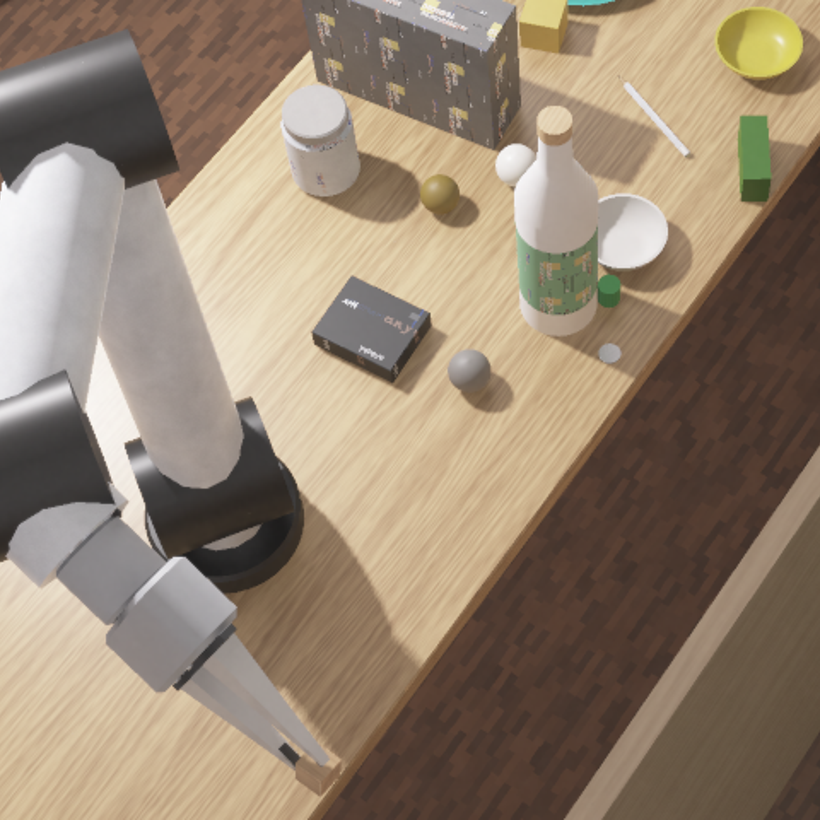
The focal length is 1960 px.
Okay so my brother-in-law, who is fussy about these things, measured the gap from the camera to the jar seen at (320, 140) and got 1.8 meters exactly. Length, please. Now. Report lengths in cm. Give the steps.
Depth = 180.0 cm (from the question)
Edge pixels: (309, 85), (331, 194)
Apparent size = sqrt((331 - 309)**2 + (194 - 85)**2) = 111 px
Physical size = depth * apparent size / focal length = 180.0 * 111 / 1960 = 10.2 cm
